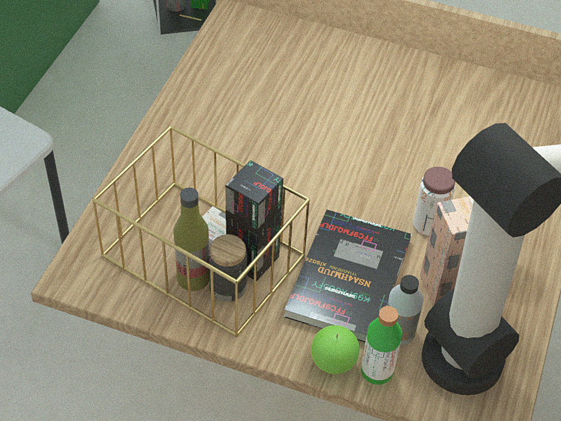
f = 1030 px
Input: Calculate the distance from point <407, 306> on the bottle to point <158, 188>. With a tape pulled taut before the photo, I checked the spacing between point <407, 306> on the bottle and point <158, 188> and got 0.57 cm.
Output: It looks closer to 0.57 m, so I'd double-check that 0.57 cm.
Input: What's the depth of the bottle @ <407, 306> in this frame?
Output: Roughly 1.7 m from the viewpoint.
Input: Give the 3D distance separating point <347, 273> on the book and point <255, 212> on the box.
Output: About 0.24 m.
